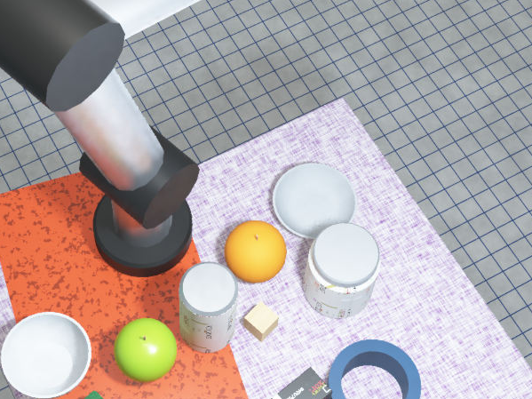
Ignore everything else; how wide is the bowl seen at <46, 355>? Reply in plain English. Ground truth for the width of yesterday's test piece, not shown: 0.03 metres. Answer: I'd put it at 0.1 metres.
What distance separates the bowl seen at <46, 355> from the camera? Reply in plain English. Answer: Somewhere near 1.51 metres.
